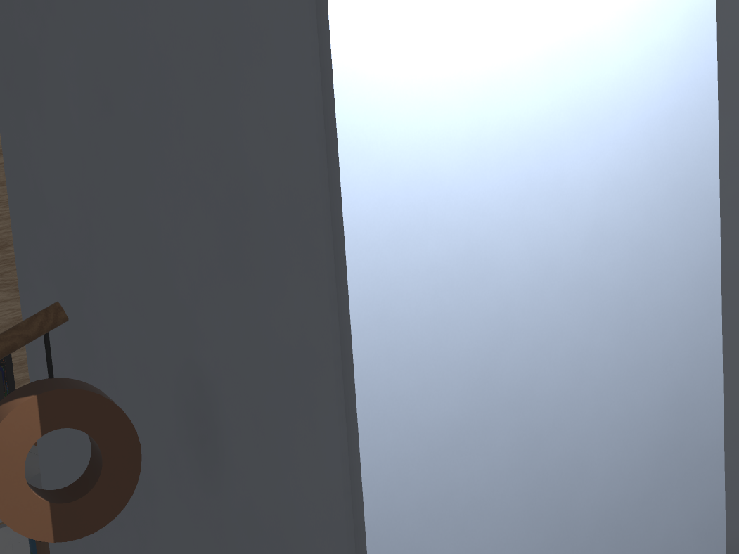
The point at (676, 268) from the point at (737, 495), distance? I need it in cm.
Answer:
about 45.5 cm
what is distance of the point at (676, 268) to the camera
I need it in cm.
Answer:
about 65.2 cm
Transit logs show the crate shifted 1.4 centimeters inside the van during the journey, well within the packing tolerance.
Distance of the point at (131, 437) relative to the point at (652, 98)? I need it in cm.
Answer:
about 25.4 cm
